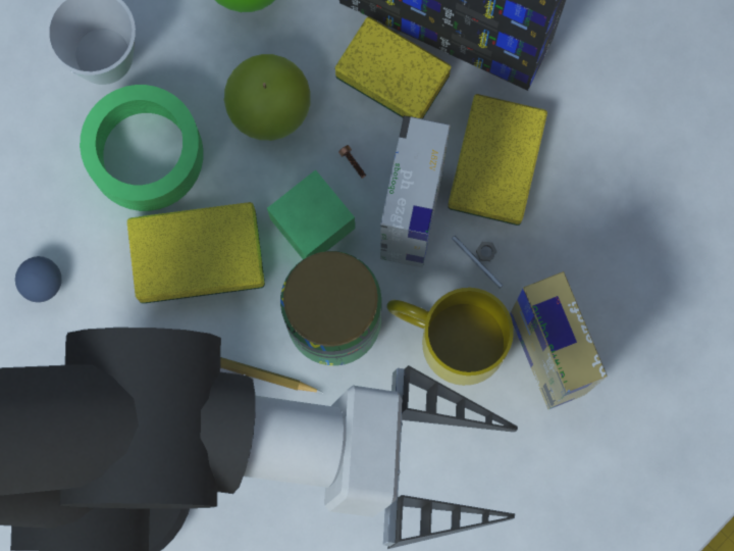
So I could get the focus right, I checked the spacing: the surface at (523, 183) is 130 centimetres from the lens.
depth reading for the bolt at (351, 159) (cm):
132
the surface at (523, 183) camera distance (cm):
130
